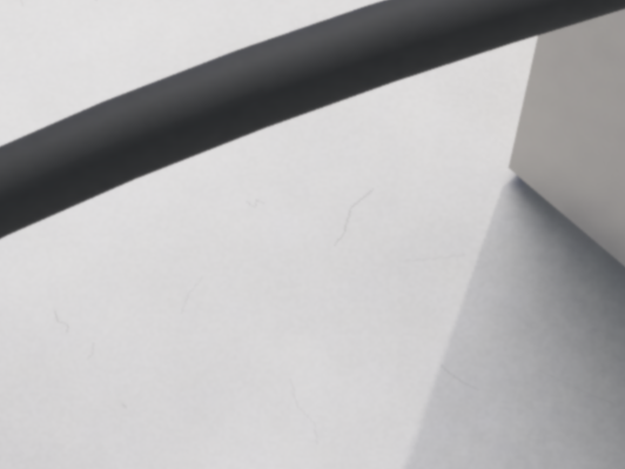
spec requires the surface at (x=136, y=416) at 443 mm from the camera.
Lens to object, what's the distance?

414 mm

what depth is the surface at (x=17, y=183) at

235 mm

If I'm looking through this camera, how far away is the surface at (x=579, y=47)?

399 mm

